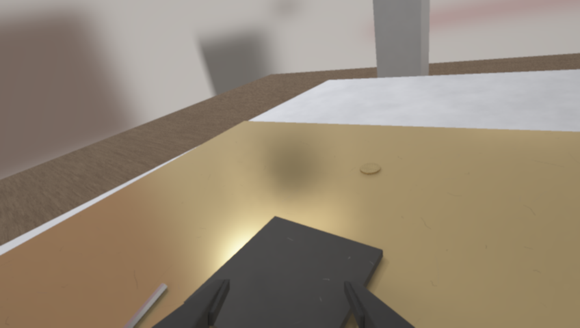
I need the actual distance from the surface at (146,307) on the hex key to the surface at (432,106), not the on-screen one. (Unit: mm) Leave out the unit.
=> 382
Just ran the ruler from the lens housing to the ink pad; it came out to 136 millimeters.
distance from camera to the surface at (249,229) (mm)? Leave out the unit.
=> 222
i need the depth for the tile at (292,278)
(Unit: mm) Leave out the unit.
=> 165
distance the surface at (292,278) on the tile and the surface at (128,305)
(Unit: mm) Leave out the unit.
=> 106
